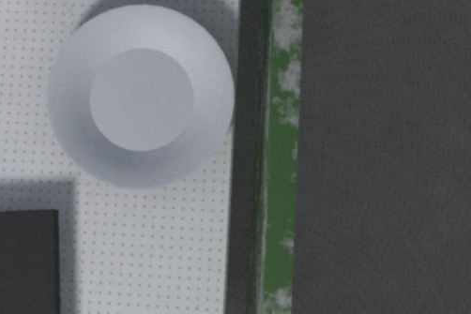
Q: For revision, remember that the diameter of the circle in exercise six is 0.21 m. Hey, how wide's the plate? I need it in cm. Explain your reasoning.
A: Depth ≈ 88.7 cm
Edge pixels: (47, 97), (234, 97)
Span in the image = 234 − 47 = 187 px
Focal length ≈ 1010 px
True span = depth × span in the image ÷ focal length = 88.7 × 187 ÷ 1010 = 16.4 cm
